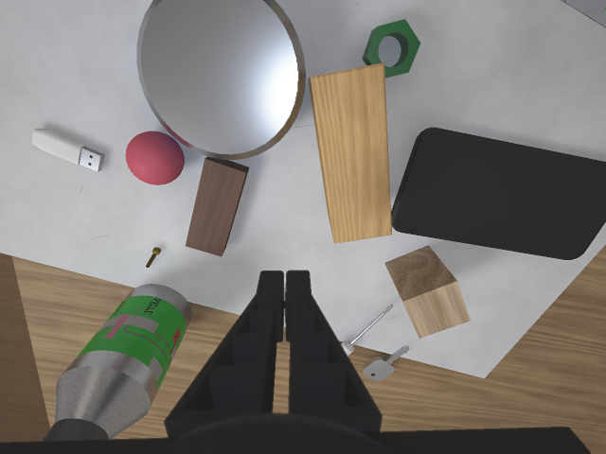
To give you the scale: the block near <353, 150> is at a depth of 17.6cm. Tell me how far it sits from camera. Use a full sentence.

The camera sees the block near <353, 150> at a depth of 17.6cm.

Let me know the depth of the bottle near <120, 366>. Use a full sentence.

The distance from the camera to the bottle near <120, 366> is 20.4cm.

